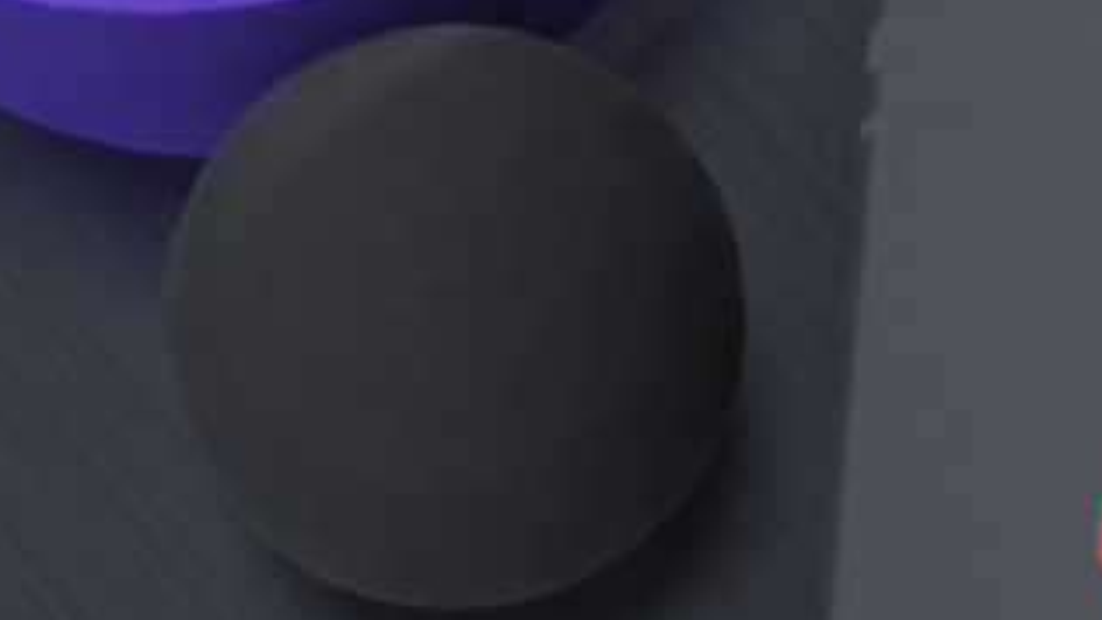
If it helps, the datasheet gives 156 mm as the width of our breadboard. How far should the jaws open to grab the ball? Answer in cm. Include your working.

Depth ≈ 41.5 cm
Endpoints: (249, 522), (659, 111)
Apparent span = sqrt((659 - 249)^2 + (522 - 111)^2) = 581 px
Focal length ≈ 4370 px
Real span = depth * apparent span / focal length = 41.5 * 581 / 4370 = 5.5 cm
